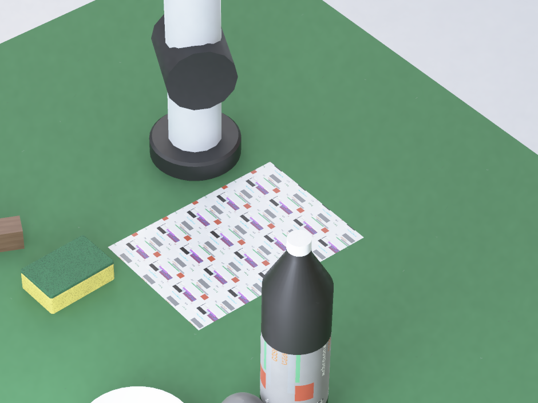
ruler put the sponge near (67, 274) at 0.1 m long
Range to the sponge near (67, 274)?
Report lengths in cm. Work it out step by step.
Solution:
Physical span = 10.0 cm (as stated)
Endpoints: (31, 295), (104, 253)
Span in pixels = √((104 − 31)² + (295 − 253)²) = 84 px
Focal length ≈ 2000 px
Depth = focal length × physical span ÷ span in pixels = 2000 × 10.0 ÷ 84 = 238.1 cm
